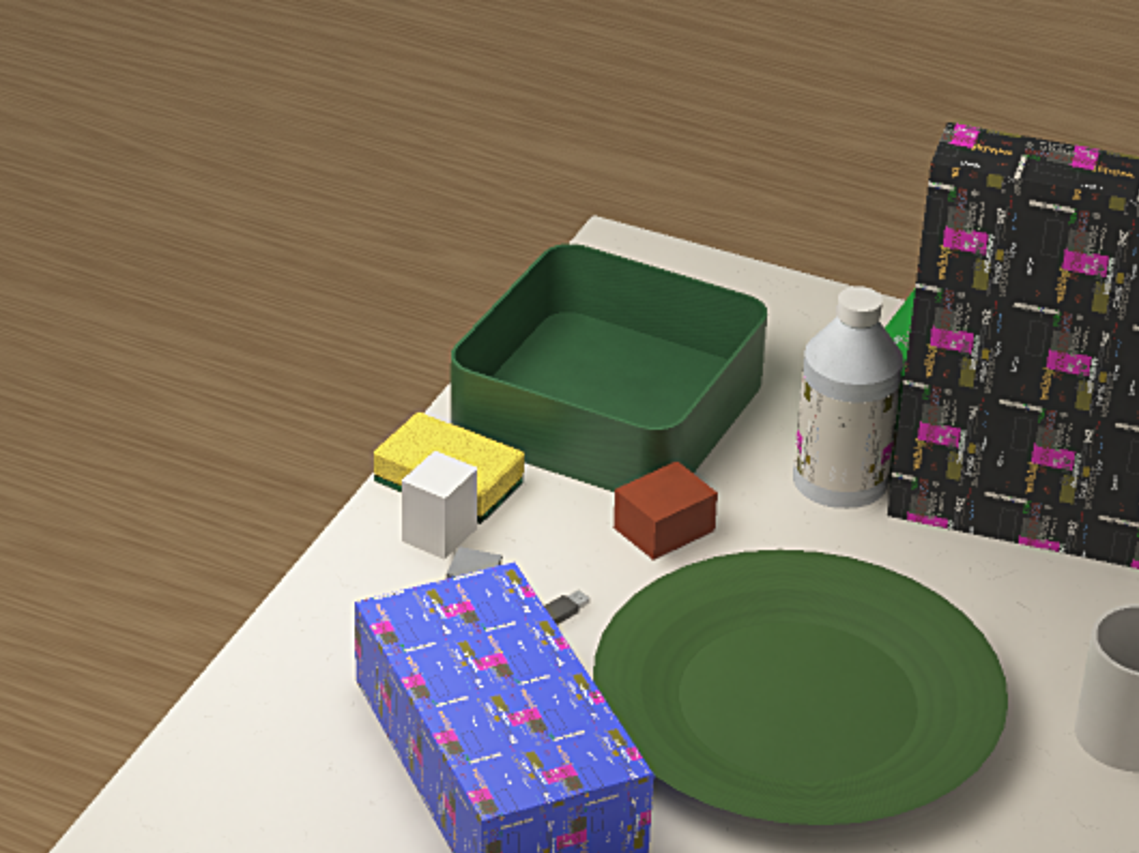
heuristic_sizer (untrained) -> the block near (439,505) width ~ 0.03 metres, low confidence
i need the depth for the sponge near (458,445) 2.1 metres
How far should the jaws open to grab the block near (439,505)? 0.05 metres
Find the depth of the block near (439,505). 2.02 metres
